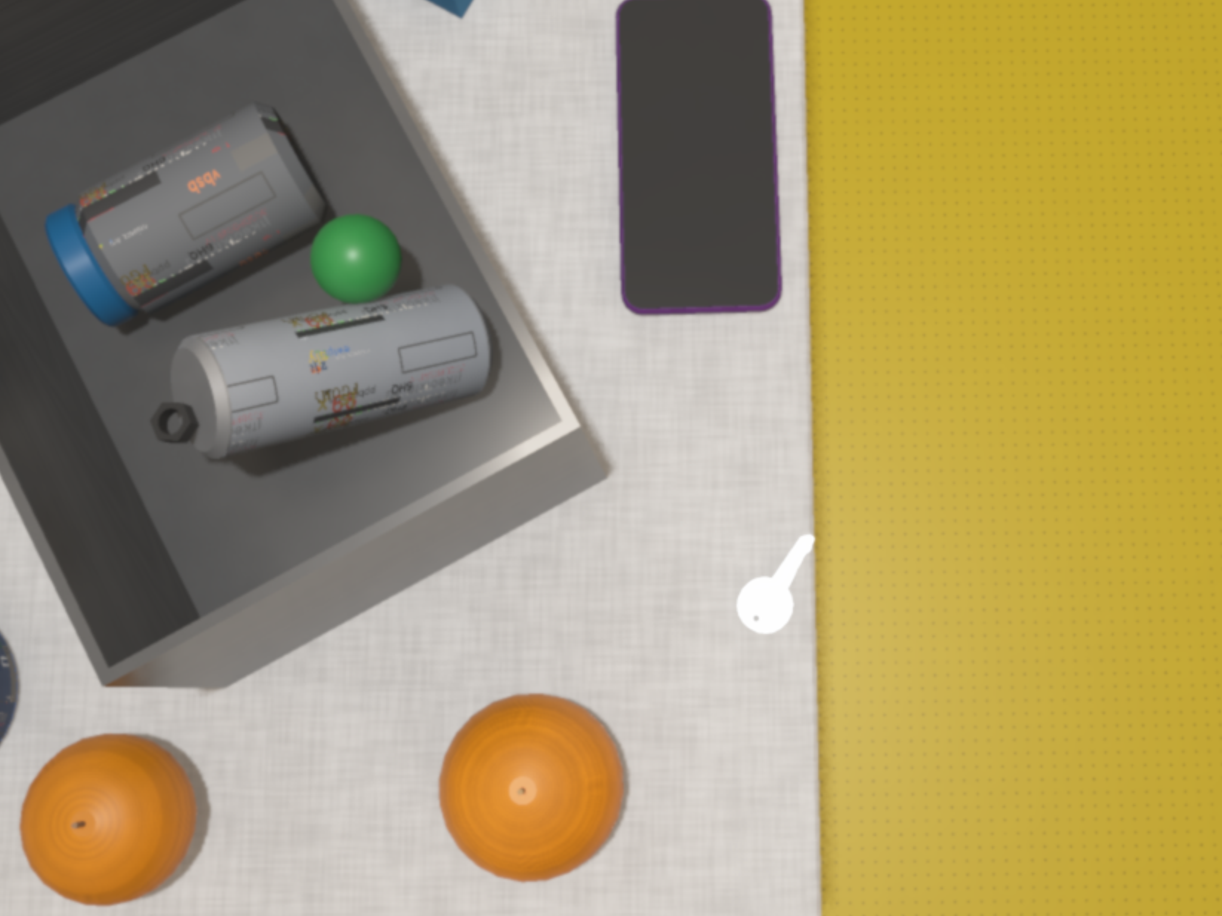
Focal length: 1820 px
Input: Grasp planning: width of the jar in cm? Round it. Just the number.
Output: 6
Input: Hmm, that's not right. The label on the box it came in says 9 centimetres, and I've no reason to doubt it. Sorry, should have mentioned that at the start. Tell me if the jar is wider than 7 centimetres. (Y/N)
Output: Y
